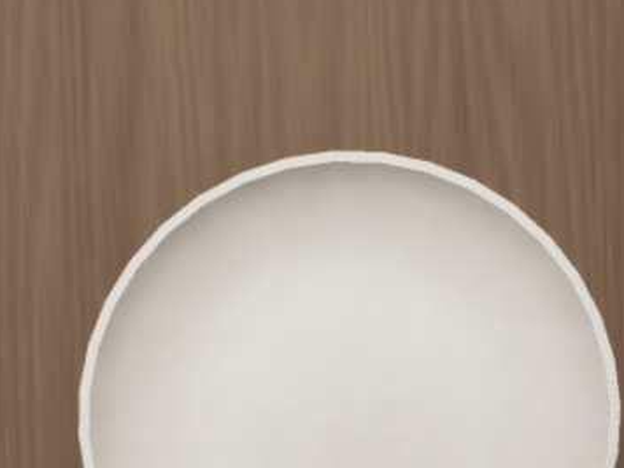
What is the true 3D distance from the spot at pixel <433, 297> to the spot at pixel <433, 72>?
73 mm
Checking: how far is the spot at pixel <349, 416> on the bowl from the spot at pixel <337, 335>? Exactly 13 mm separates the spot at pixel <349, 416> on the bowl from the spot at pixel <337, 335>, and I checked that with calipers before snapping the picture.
13 mm
